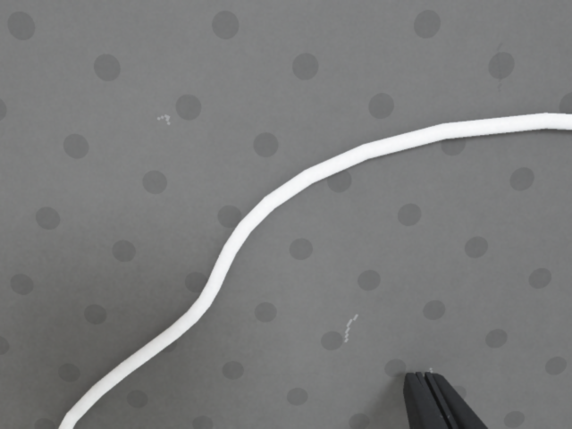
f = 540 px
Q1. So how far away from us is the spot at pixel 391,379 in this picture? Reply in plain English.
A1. 0.143m or so.

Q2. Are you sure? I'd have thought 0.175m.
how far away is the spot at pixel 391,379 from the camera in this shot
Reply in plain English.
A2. It's 0.143m away.

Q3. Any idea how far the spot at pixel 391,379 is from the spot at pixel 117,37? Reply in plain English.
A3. Roughly 0.107m.

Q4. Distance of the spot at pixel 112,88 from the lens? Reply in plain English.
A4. 0.114m from the camera.

